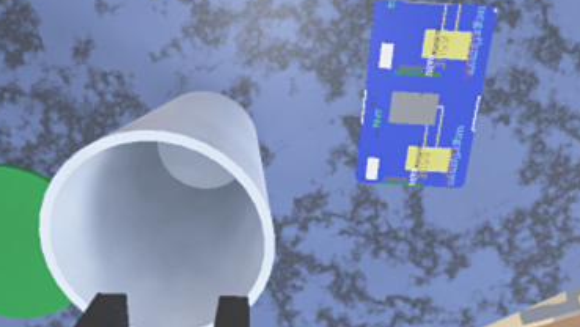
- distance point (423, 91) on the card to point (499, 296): 12 cm.
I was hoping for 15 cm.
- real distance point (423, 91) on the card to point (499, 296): 12 cm.
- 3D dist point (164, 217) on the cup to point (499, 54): 17 cm.
